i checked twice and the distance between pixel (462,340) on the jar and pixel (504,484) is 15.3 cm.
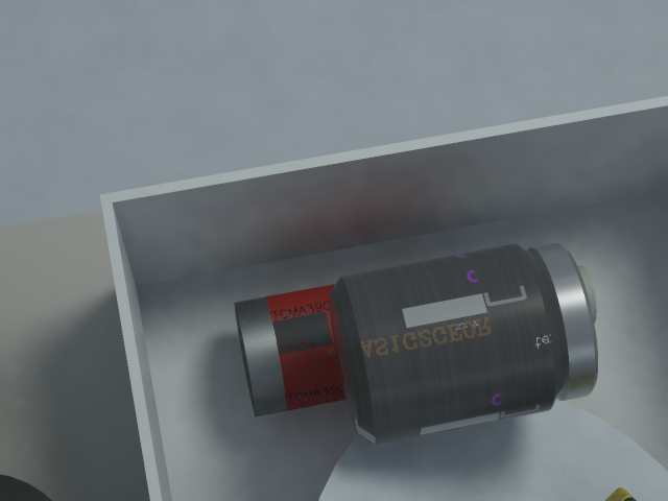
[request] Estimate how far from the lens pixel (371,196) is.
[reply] 91.3 cm
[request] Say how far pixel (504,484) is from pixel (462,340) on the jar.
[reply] 15.3 cm
